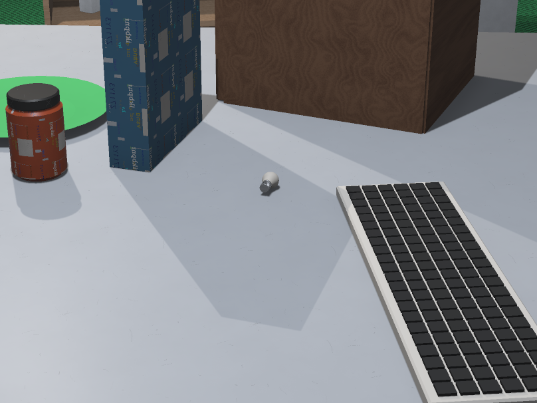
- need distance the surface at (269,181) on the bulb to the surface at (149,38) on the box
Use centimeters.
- 22.7 cm.
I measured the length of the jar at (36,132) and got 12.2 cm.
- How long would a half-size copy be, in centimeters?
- 6.1 cm.
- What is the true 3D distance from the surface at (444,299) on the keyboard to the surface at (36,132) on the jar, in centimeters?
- 54.2 cm.
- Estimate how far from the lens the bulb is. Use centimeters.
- 128.7 cm.
